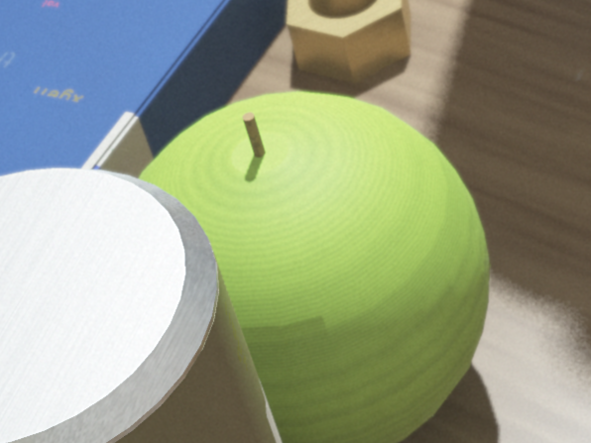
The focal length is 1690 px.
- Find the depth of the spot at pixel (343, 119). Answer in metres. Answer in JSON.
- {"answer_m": 0.35}
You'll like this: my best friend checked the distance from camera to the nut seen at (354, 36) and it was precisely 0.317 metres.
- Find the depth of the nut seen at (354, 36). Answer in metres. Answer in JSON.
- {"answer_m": 0.317}
